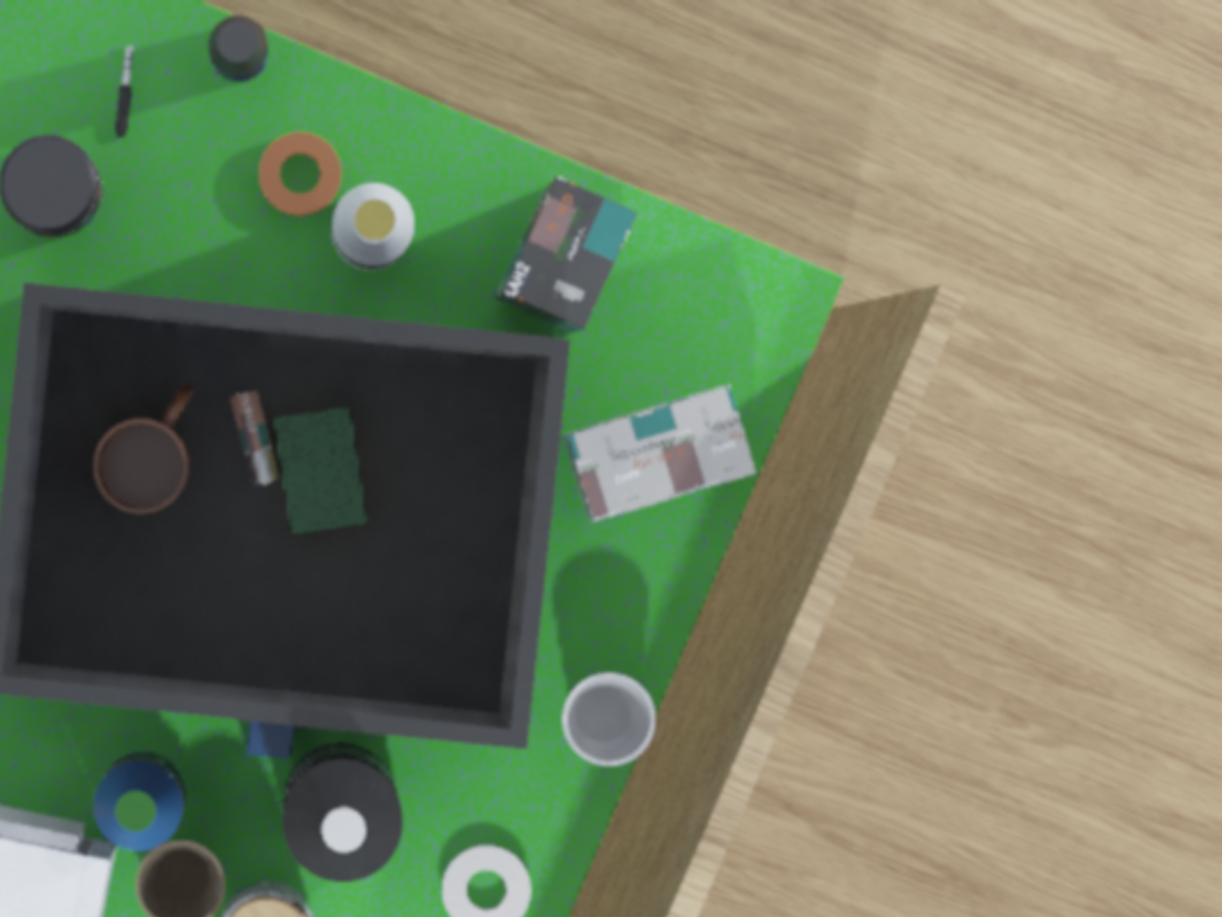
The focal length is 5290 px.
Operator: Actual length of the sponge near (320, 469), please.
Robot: around 0.09 metres
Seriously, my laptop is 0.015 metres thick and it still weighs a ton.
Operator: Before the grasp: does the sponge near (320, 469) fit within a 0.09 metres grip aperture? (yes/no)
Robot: Yes
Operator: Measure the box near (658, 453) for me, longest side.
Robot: Somewhere around 0.13 metres.
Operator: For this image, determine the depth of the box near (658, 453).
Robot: Close to 3.98 metres.
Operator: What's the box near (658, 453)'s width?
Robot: Approximately 0.07 metres.
